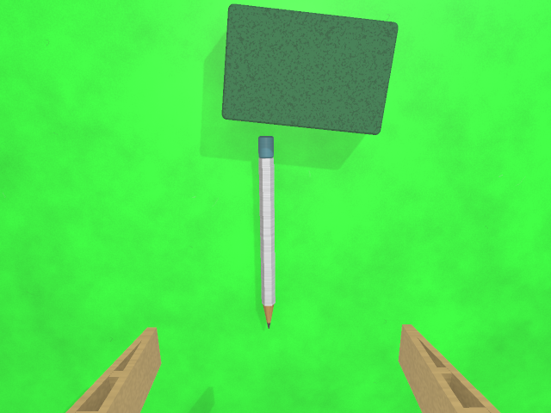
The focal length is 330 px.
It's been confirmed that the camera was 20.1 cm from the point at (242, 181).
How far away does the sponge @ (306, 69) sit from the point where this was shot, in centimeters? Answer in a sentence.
The scene depth at the sponge @ (306, 69) is 16.5 cm.
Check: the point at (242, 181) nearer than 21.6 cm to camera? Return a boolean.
True
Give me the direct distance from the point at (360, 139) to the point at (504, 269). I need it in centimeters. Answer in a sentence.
A straight line from the point at (360, 139) to the point at (504, 269) would be 12.8 cm long.
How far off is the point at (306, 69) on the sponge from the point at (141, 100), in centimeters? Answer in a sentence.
The segment joining the point at (306, 69) on the sponge and the point at (141, 100) has a length of 9.5 cm.
